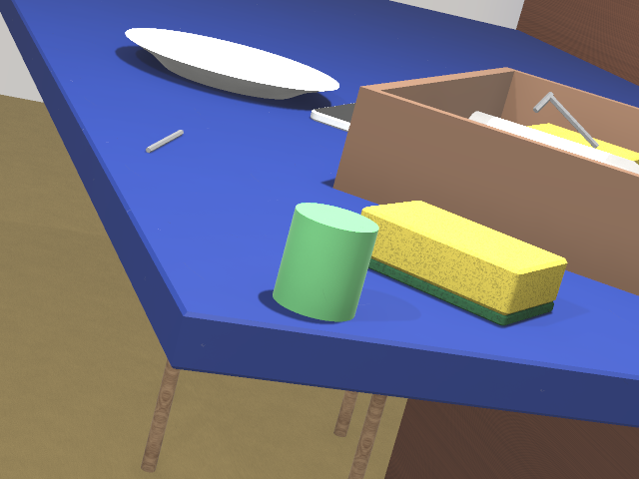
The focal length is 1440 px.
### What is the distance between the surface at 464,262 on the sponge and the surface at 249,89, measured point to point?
It's about 0.509 m.

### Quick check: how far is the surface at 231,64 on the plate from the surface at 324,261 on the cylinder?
About 0.708 m, straight-line.

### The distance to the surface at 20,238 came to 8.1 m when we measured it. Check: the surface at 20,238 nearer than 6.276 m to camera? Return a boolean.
false

